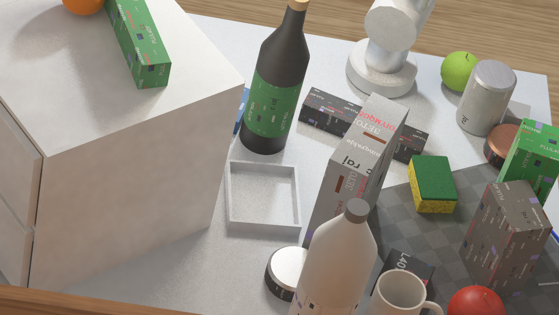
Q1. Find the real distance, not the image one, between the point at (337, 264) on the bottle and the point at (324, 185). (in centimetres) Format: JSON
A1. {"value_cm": 22}

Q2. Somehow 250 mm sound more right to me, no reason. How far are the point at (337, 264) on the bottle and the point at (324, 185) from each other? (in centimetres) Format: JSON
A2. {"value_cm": 22}

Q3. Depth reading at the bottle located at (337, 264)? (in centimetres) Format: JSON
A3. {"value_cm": 201}

